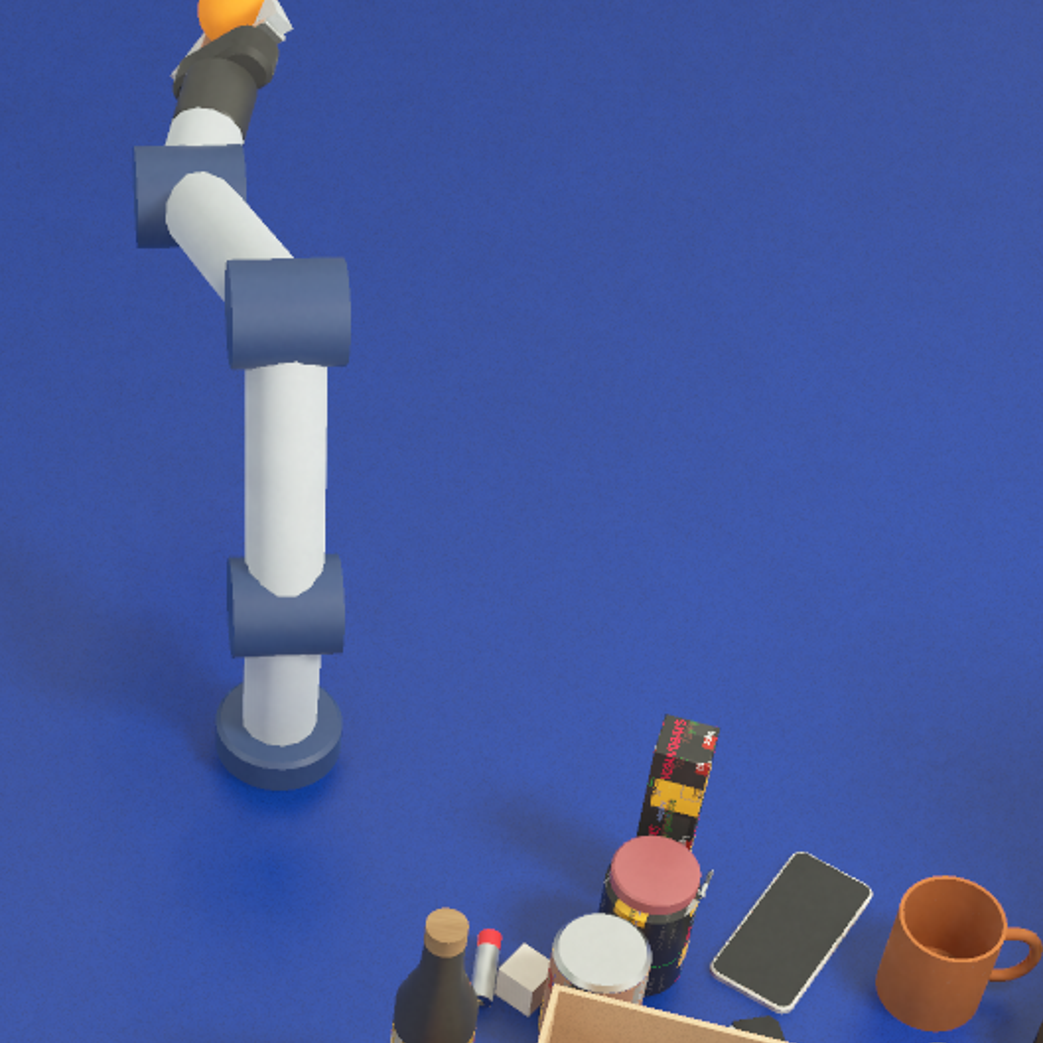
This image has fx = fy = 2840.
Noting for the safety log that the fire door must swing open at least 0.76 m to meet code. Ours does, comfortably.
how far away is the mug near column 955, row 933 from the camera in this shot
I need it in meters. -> 2.24
